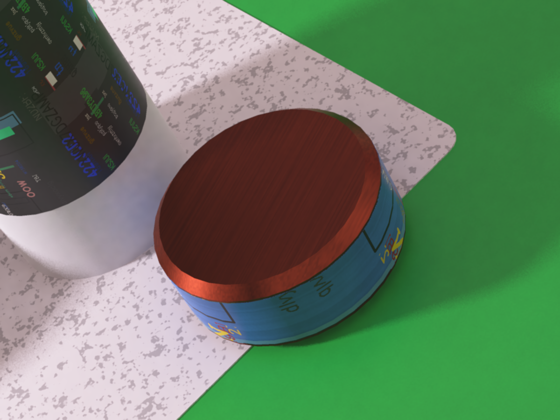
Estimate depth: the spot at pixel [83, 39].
about 56.3cm
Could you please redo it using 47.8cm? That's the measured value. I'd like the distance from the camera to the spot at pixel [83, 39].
47.8cm
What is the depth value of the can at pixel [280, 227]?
about 46.3cm
